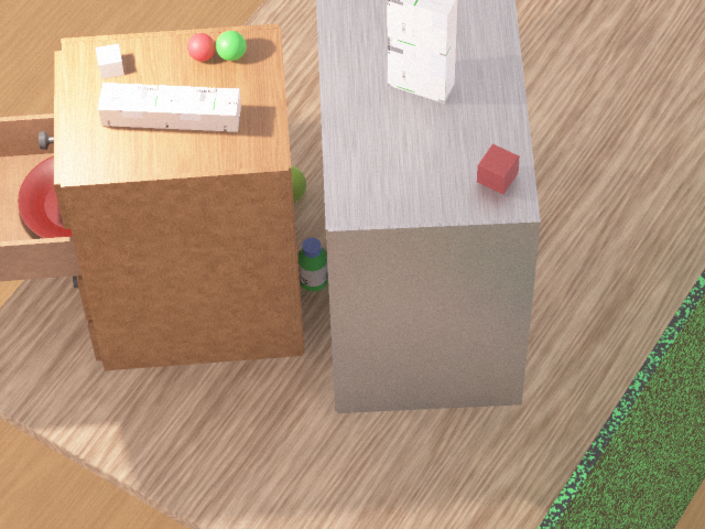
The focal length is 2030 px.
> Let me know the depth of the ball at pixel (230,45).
2.87 metres, roughly.
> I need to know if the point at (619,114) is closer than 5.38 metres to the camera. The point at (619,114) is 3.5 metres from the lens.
Yes.
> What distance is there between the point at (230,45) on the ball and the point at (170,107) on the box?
It comes to 0.14 metres.
